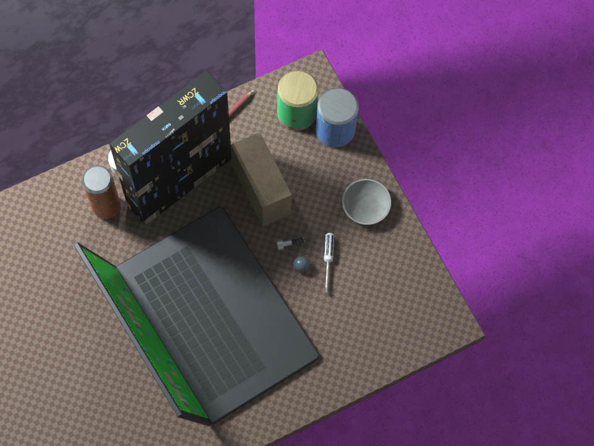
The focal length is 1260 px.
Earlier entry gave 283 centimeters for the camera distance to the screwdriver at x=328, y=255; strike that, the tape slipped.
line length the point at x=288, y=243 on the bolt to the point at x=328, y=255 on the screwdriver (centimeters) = 8
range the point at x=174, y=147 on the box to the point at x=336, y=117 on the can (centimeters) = 32
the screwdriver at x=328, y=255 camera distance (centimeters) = 226
